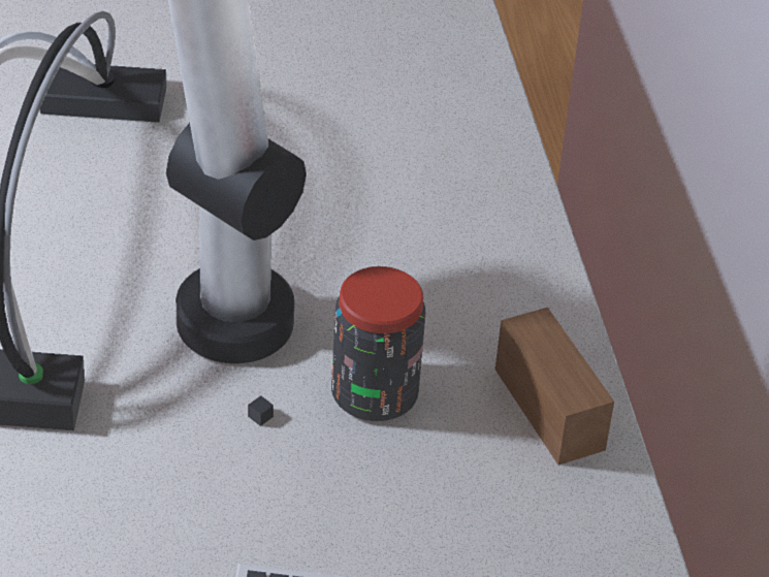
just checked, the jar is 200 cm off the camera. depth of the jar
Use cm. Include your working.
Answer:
Depth ≈ 200.0 cm (as stated)
So the depth is 200.0 cm.
